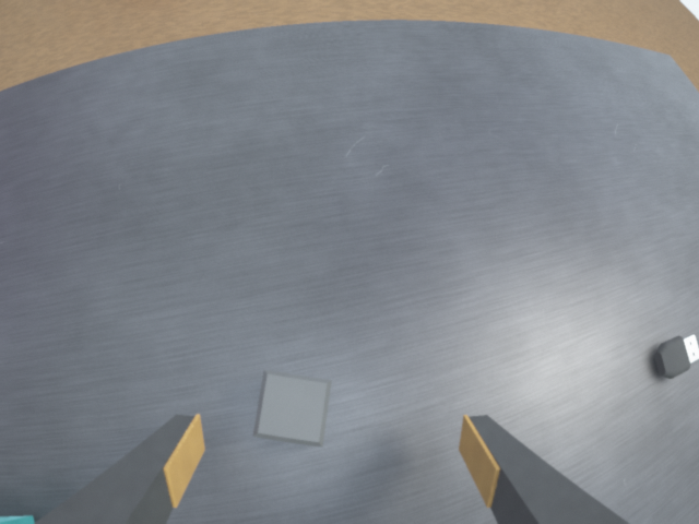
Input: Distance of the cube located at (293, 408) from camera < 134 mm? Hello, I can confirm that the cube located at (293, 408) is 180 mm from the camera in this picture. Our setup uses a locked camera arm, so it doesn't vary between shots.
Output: nope
